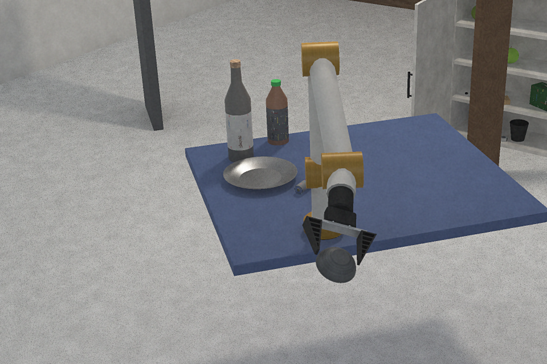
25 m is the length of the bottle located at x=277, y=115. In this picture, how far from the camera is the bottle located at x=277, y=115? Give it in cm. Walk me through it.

25 m can't be right, so I'll go by the picture.
True size ≈ 20.5 cm
Endpoints: (275, 79), (278, 145)
Size in the image = sqrt((278 - 275)^2 + (145 - 79)^2) = 66 px
Focal length ≈ 860 px
Distance = focal length * true size / size in the image = 860 * 20.5 / 66 = 267.1 cm
